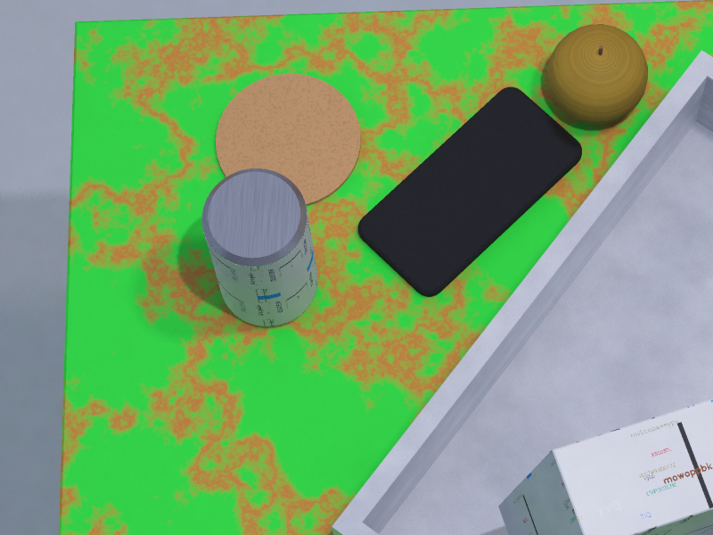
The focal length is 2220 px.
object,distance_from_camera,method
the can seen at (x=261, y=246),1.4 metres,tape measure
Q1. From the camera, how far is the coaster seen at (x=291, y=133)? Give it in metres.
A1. 1.56 metres.

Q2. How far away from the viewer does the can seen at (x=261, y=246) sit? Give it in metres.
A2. 1.4 metres.

